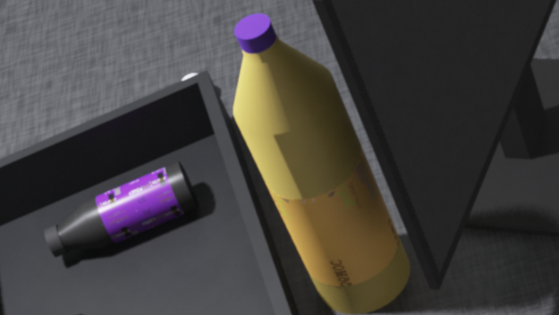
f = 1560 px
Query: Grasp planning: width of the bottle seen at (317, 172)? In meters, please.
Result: Measured across, the bottle seen at (317, 172) comes to 0.09 m.
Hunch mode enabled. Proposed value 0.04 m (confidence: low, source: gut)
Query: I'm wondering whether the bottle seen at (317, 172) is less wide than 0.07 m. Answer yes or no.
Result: no
